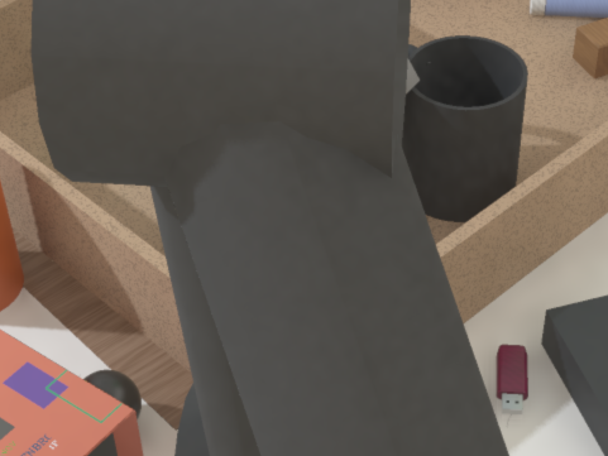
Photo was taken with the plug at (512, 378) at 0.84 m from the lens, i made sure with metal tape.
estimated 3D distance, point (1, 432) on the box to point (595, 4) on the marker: 0.62 m
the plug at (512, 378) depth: 0.84 m
